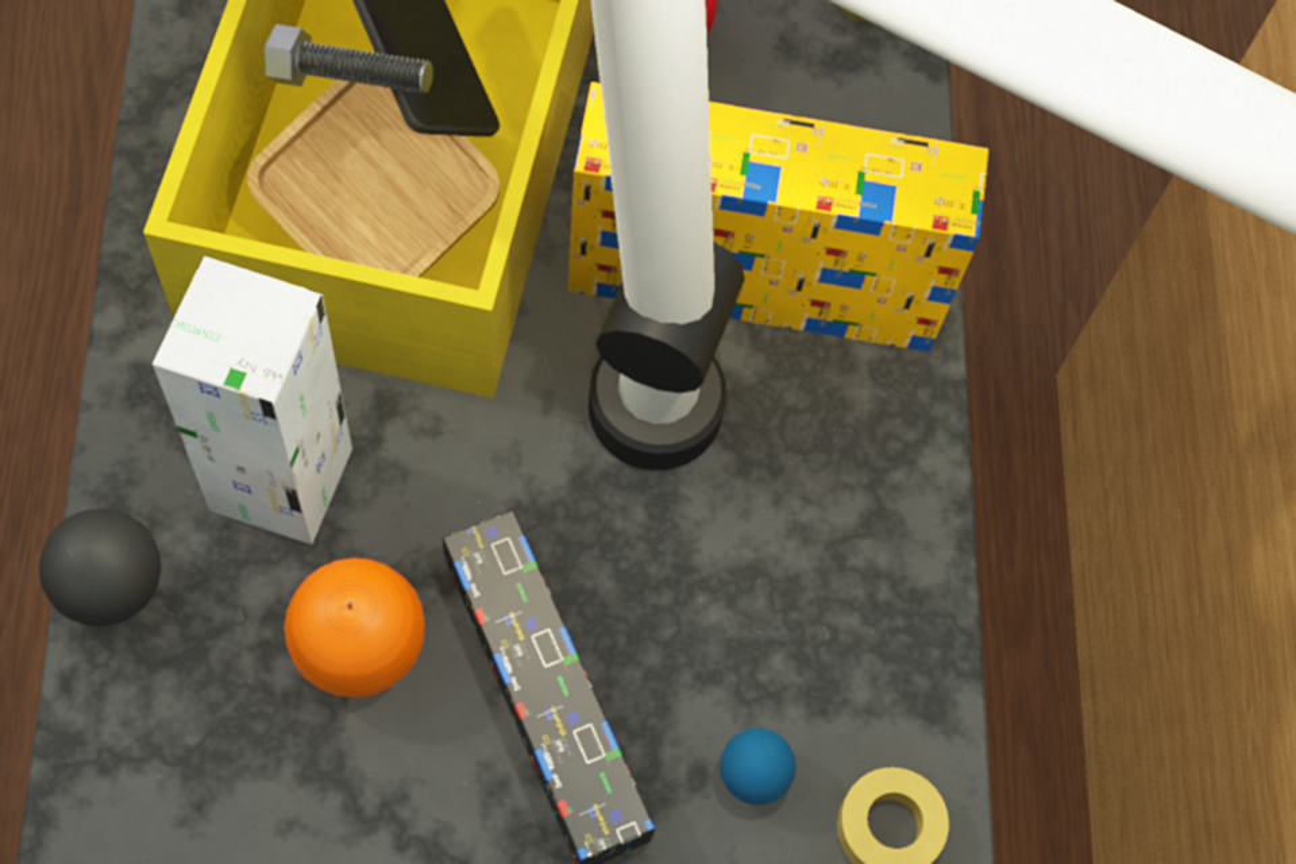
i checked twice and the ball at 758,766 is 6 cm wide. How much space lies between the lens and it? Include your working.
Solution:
True span = 6.0 cm (given)
Endpoints: (720, 766), (795, 766)
Apparent span = 795 - 720 = 75 px
Focal length ≈ 2000 px
Depth = focal length · true span / apparent span = 2000 · 6.0 / 75 = 160.0 cm
